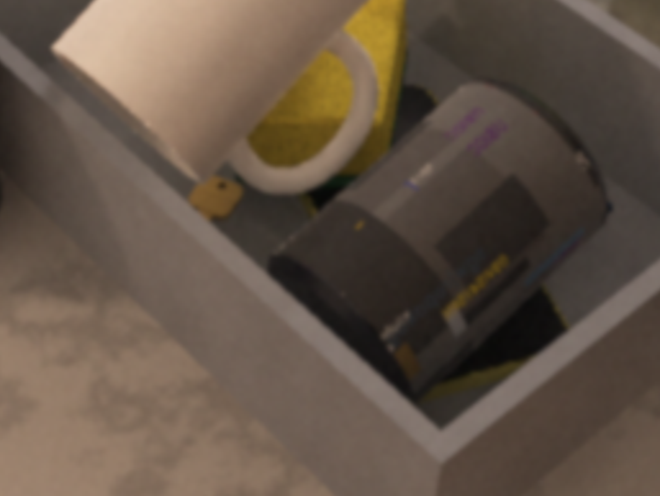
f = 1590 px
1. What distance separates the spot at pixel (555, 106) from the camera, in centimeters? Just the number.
68
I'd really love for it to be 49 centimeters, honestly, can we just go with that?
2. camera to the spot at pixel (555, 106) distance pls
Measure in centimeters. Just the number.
68
